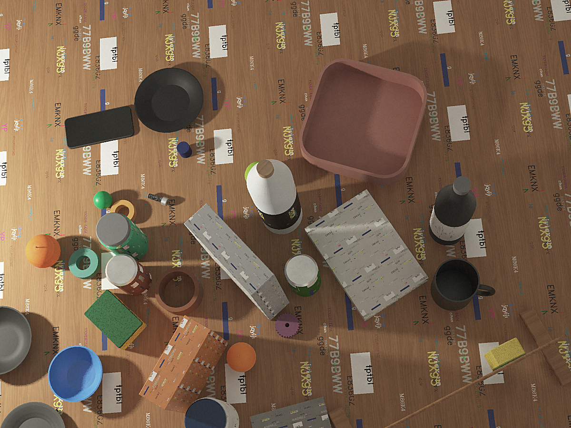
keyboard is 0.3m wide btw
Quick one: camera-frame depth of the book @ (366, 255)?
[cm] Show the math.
Physical span ≈ 22.9 cm
Edges: (336, 208), (397, 300)
Span in the image = √((397 − 336)² + (300 − 208)²) = 110 px
Focal length ≈ 830 px
Distance from the camera = focal length × physical span ÷ span in the image = 830 × 22.9 ÷ 110 = 172.8 cm
